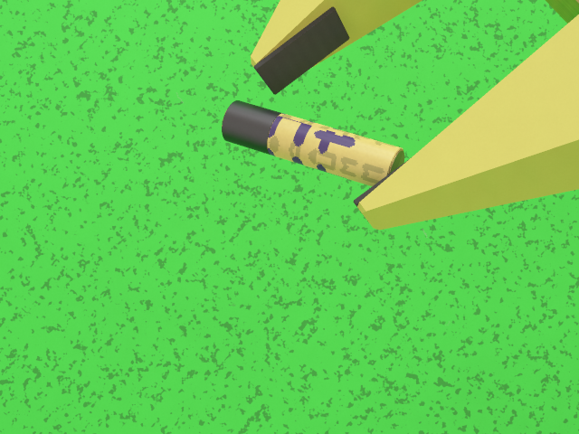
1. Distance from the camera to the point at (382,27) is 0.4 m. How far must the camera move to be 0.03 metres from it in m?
0.37 metres
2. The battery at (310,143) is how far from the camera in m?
0.199 metres
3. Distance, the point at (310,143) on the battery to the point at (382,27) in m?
0.214 metres
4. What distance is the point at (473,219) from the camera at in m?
0.39 metres
